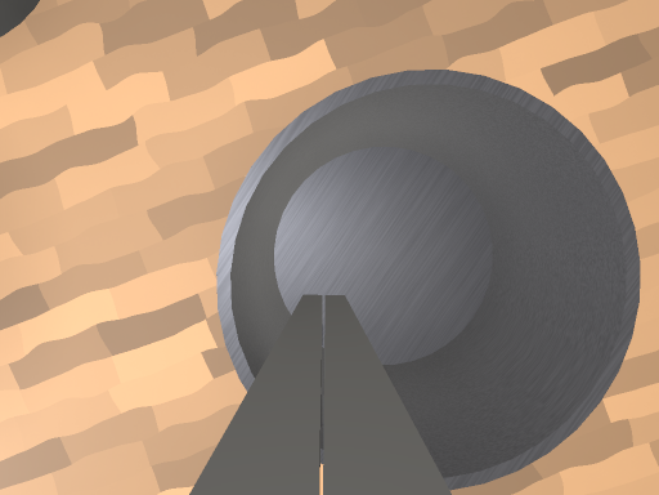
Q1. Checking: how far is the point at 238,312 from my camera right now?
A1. 9.8 cm

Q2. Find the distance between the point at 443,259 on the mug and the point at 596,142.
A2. 7.6 cm

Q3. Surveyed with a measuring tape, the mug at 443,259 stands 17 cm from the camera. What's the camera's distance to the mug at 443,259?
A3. 17 cm

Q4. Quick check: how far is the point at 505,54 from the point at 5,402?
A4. 24.6 cm

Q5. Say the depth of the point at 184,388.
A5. 17.7 cm

